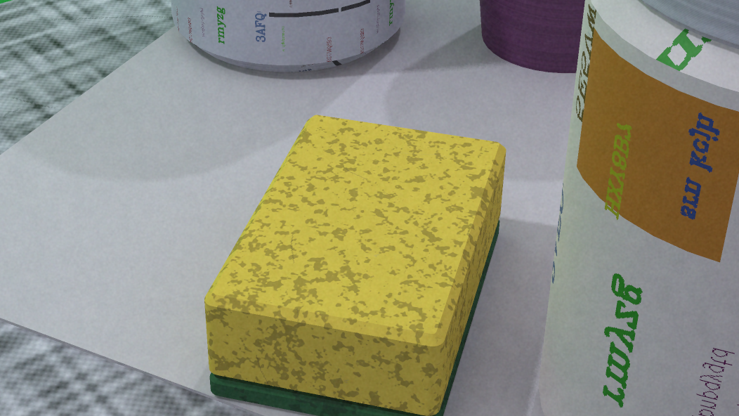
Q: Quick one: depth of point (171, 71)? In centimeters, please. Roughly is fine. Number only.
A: 46
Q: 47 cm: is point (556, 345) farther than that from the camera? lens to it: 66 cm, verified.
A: yes
